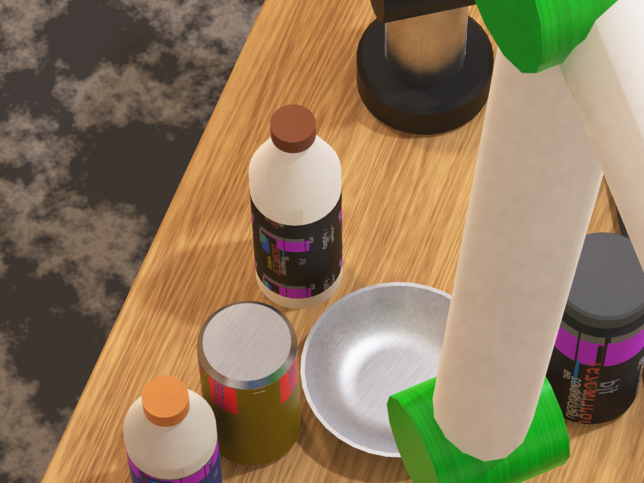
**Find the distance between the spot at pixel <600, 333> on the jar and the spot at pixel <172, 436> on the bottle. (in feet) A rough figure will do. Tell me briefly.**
That's roughly 1 foot.

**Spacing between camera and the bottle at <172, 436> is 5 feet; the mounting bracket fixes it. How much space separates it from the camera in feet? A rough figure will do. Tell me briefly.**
That's given as 5 feet.

